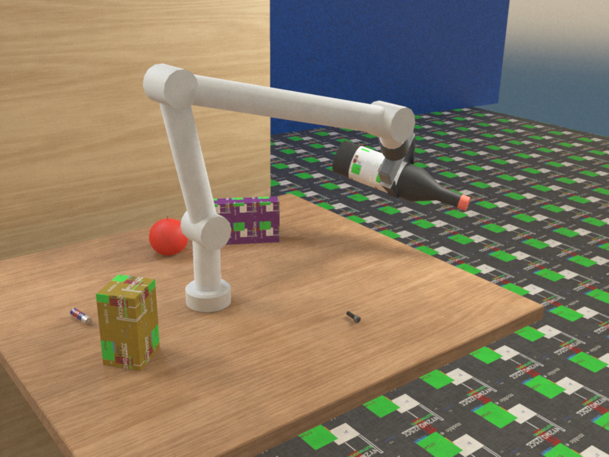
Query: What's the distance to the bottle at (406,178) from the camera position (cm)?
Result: 152
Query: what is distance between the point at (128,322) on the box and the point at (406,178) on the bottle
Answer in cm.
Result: 70
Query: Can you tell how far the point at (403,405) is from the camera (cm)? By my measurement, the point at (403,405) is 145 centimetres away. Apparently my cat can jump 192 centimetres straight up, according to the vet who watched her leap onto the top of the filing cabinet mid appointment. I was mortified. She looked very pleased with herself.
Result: 145
